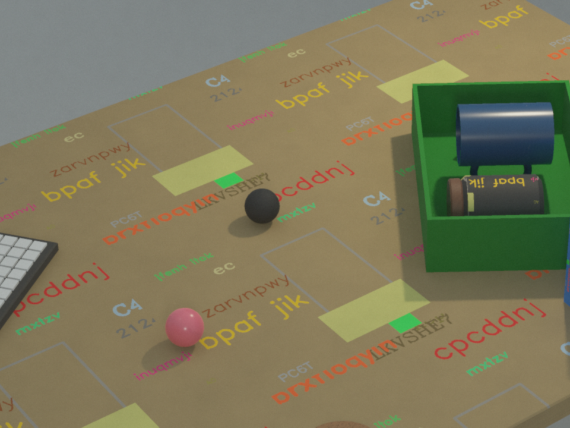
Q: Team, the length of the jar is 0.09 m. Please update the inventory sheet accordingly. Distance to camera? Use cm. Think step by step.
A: Real size ≈ 9.0 cm (as stated)
Edge pixels: (447, 196), (543, 194)
Size in the image = sqrt((543 - 447)^2 + (196 - 194)^2) = 96 px
Focal length ≈ 1730 px
Distance = focal length * real size / size in the image = 1730 * 9.0 / 96 = 162.2 cm
